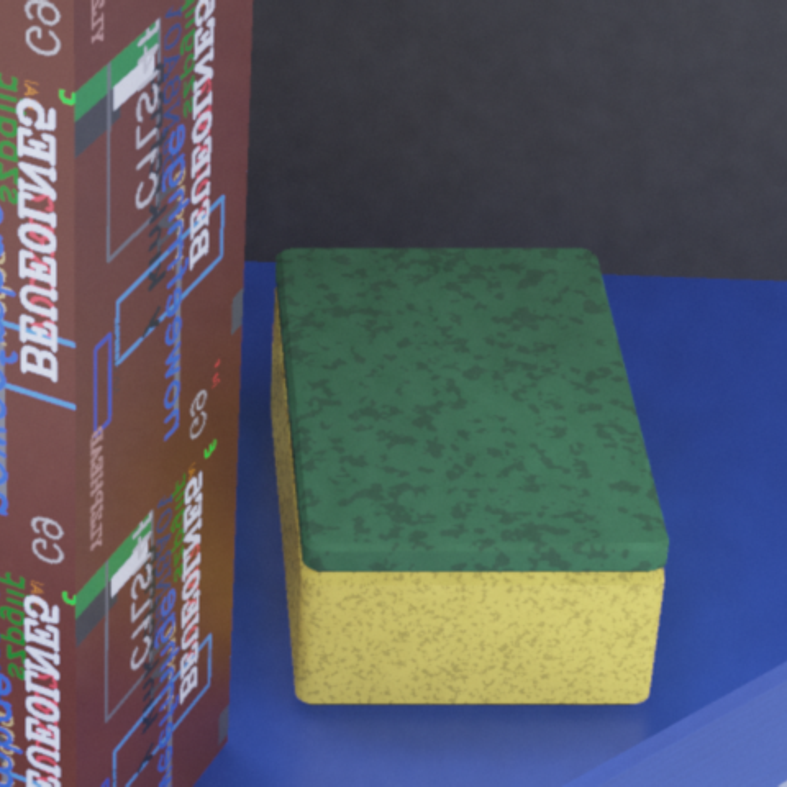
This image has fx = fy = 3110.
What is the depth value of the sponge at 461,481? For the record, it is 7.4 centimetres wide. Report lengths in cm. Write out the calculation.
Real span = 7.4 cm (given)
Endpoints: (277, 477), (651, 477)
Apparent span = 651 - 277 = 374 px
Distance from the camera = focal length * real span / apparent span = 3110 * 7.4 / 374 = 61.5 cm
